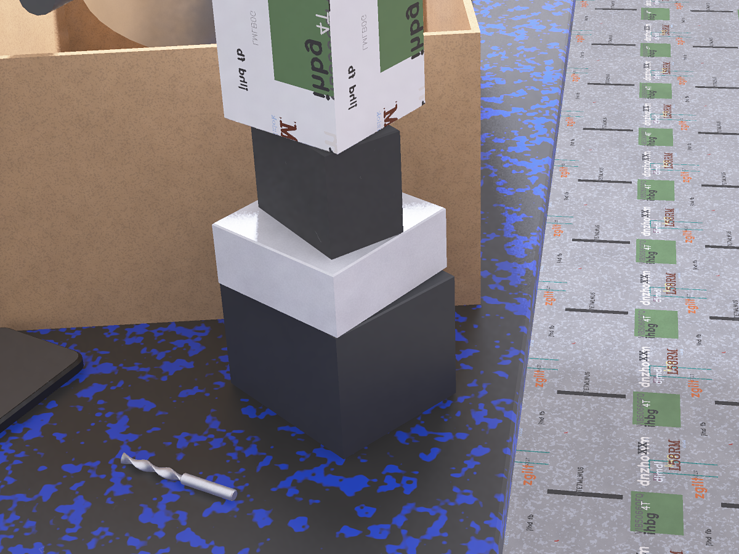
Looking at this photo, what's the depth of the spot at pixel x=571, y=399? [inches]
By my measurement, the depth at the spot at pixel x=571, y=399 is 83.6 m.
About 83.6 in, going by the photo. Is 83.6 m a typo?
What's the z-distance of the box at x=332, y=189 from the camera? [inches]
~25.2 in
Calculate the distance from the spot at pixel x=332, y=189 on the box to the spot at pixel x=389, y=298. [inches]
~2.9 in
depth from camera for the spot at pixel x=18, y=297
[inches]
~31.9 in
